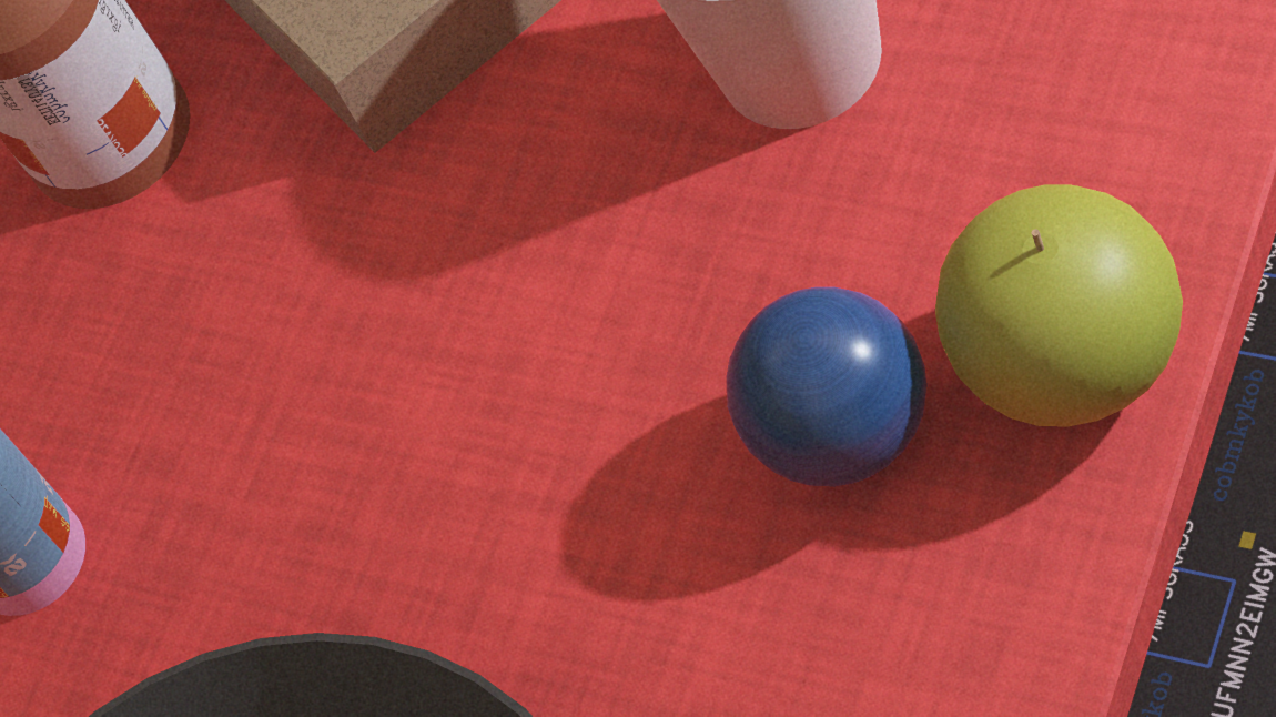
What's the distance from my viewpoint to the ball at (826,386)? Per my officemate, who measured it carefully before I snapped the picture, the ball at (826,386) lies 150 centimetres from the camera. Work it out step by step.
Distance = 150.0 cm (your figure)
No estimate is needed, so the answer is 150.0 cm.
